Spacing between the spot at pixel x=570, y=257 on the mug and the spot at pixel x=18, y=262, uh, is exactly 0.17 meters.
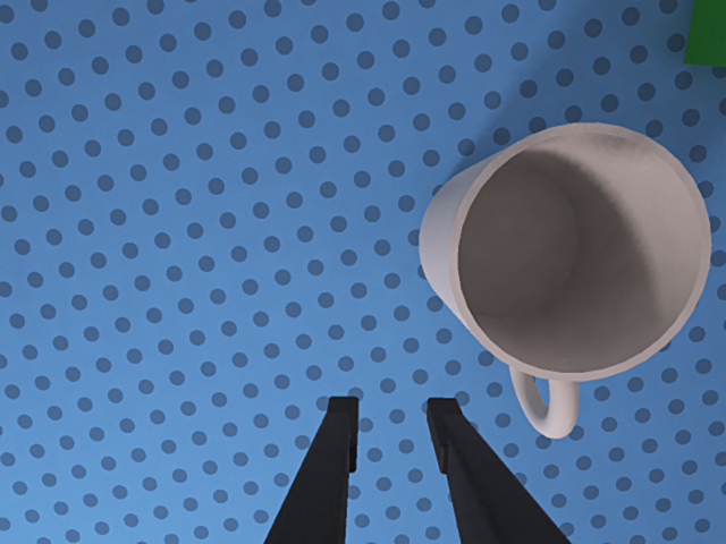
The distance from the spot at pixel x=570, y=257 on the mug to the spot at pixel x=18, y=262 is 0.17 meters.
